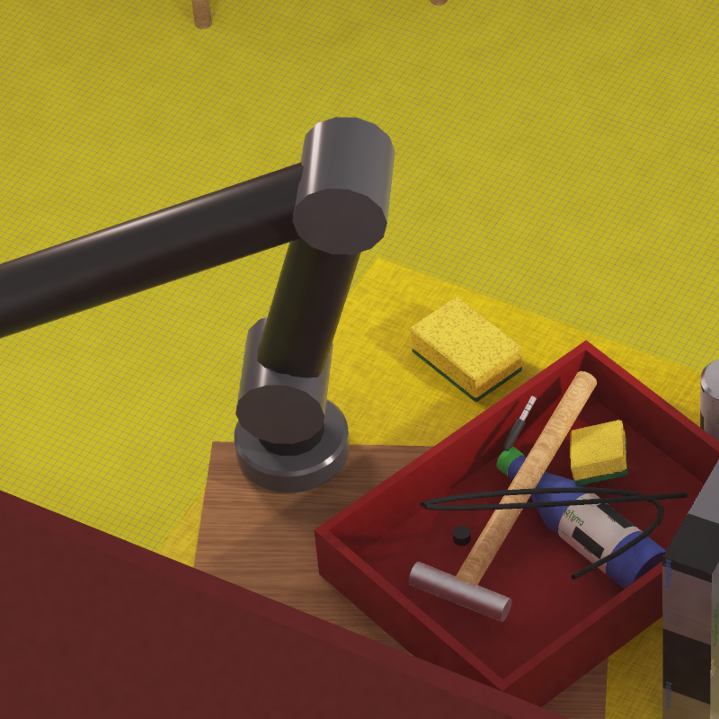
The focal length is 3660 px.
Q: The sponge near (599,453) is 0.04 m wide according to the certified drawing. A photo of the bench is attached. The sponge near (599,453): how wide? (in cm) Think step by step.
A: Actual size ≈ 4.0 cm (given)
So the width is 4.0 cm.
